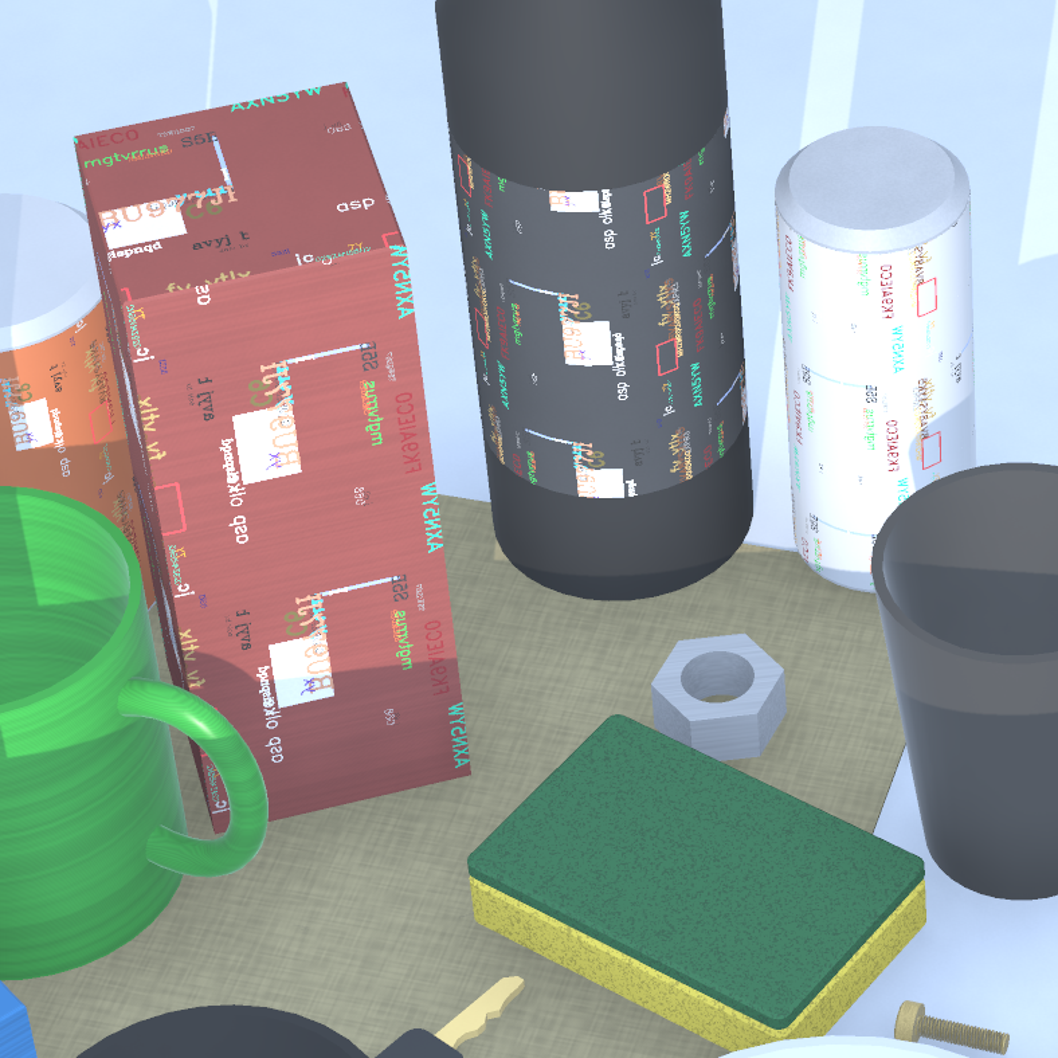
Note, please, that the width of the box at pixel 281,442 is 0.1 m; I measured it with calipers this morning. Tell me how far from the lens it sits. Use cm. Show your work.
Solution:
Real size = 10.0 cm (your figure)
Endpoints: (134, 482), (429, 429)
Size in pixels = sqrt((429 - 134)^2 + (482 - 429)^2) = 300 px
Focal length ≈ 4940 px
Distance from the camera = focal length * real size / size in pixels = 4940 * 10.0 / 300 = 164.7 cm
